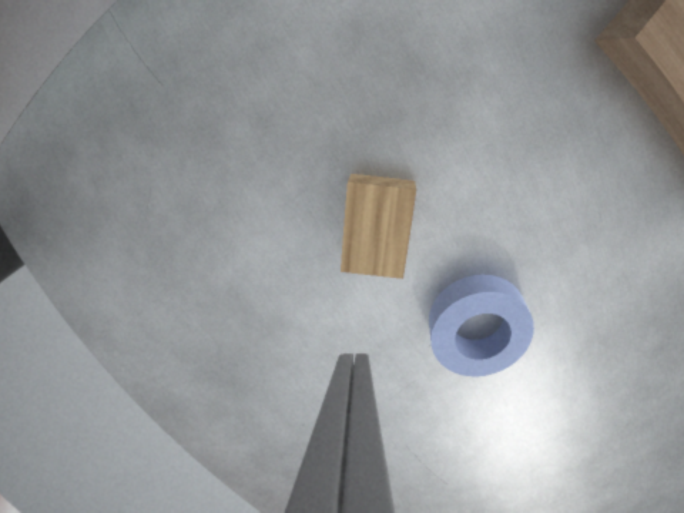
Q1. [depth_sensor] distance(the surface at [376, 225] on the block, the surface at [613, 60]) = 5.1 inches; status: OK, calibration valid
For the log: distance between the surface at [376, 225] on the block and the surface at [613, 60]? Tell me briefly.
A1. 5.1 inches

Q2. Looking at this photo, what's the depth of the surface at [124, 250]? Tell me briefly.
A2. It's 8.2 inches away.

